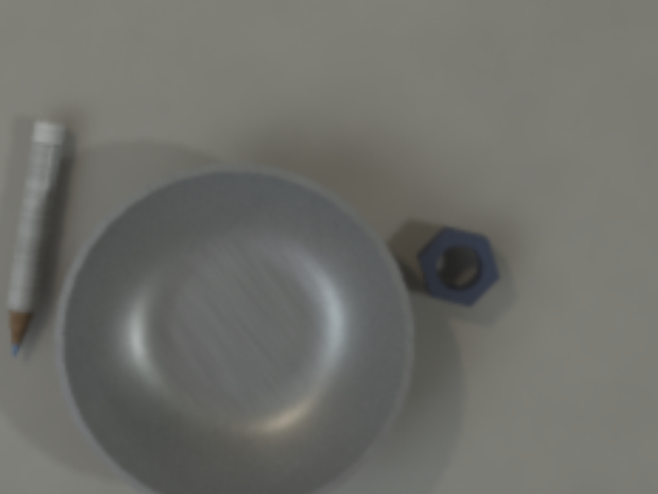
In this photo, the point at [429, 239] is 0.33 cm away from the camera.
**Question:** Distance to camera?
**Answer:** I think there's been a mix-up: it looks like 43.6 cm, not 0.33 cm.

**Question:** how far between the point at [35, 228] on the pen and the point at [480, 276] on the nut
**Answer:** roughly 16.1 cm

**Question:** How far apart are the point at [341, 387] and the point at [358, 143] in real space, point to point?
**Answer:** roughly 8.9 cm

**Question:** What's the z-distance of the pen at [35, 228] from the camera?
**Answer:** roughly 42.2 cm

